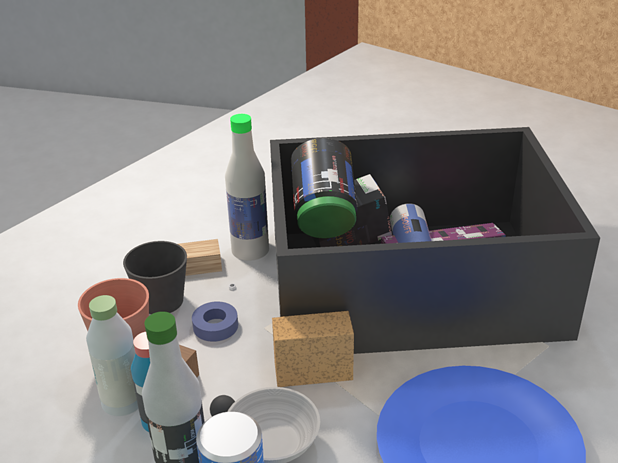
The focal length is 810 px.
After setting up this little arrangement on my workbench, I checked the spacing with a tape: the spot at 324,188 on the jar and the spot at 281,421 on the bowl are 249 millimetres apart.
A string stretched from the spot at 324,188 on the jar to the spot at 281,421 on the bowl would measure 249 millimetres.
